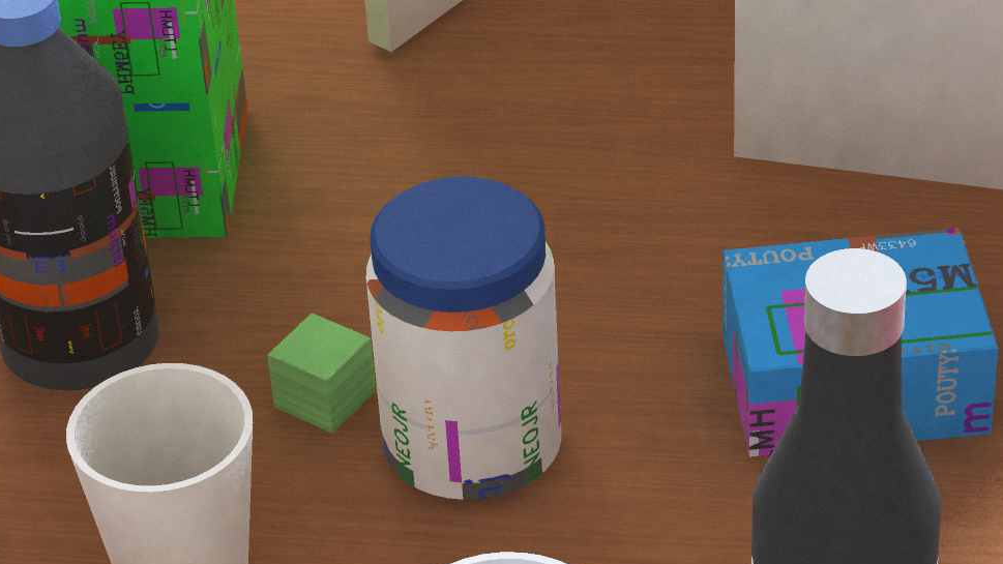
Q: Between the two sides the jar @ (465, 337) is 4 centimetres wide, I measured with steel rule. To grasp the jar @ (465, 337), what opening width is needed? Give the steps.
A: Real size = 4.0 cm (your figure)
No estimate is needed, so the answer is 4.0 cm.
